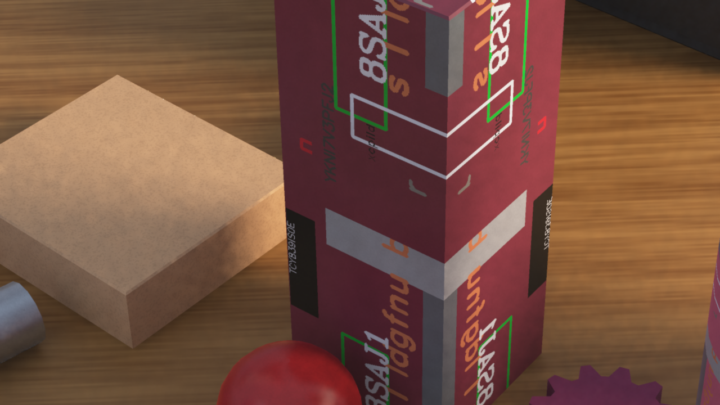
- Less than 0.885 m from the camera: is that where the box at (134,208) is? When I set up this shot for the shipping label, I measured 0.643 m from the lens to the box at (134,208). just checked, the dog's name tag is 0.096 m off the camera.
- yes
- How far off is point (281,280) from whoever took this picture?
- 0.651 m
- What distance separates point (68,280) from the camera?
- 0.629 m
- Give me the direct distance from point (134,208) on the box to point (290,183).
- 0.107 m
